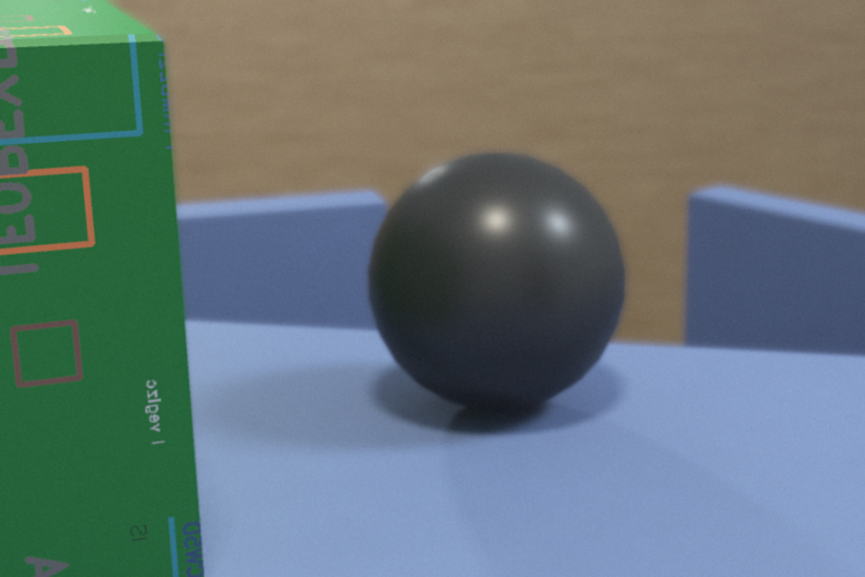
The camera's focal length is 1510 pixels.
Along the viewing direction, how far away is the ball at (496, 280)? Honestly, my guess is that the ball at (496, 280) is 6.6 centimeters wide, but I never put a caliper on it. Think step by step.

Physical span ≈ 4.1 cm
Edge pixels: (384, 218), (609, 342)
Apparent span = √((609 - 384)² + (342 - 218)²) = 257 px
Depth = focal length · physical span / apparent span = 1510 · 4.1 / 257 = 24.1 cm
